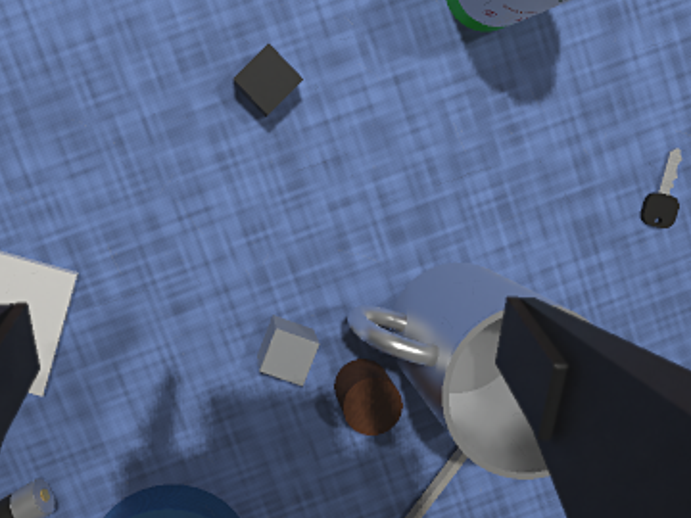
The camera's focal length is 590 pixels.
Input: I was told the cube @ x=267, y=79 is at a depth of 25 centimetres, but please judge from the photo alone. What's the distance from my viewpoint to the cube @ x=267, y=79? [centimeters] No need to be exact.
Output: 29
